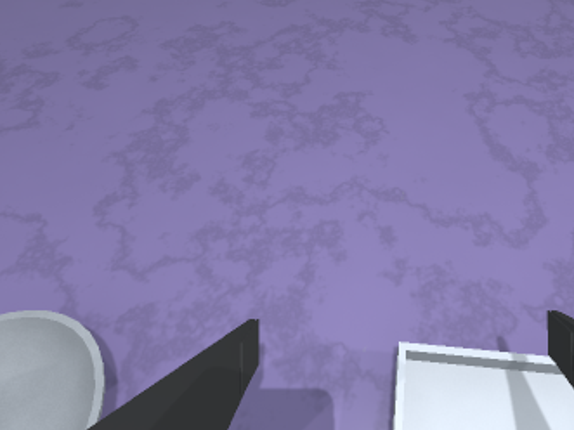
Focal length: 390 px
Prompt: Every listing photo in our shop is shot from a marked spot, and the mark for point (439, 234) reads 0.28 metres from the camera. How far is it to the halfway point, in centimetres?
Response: 14 centimetres

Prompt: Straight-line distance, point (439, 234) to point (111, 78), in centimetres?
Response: approx. 36.6 centimetres

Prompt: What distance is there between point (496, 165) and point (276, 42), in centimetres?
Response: approx. 29.1 centimetres

